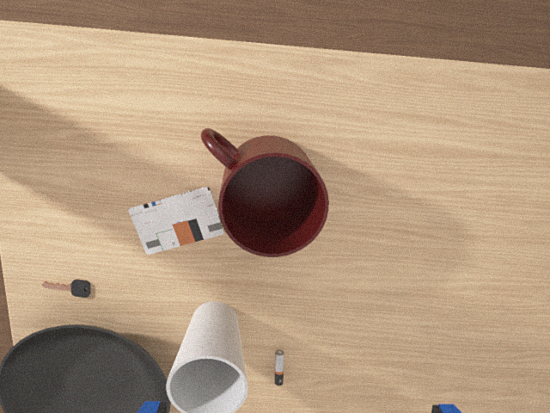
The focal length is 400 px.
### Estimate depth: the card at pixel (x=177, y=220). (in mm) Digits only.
406

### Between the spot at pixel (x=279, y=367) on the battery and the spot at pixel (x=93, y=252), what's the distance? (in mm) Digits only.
245

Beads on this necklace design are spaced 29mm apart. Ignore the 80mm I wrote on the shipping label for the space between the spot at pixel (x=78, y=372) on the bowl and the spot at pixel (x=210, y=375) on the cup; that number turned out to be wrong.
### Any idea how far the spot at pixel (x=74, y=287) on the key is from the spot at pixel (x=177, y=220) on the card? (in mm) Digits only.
138

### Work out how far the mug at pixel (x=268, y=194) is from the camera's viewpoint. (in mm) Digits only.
400

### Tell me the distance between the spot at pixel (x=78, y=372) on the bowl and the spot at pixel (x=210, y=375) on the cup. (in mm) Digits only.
171

